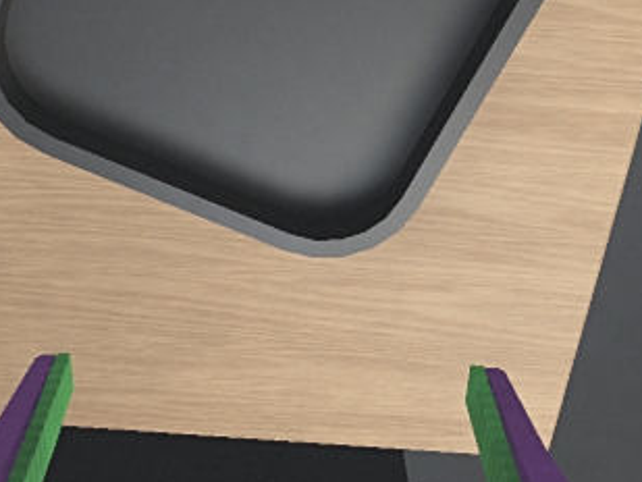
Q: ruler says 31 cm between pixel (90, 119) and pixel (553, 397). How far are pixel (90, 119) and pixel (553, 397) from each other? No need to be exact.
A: Based on your figure, 31 cm.
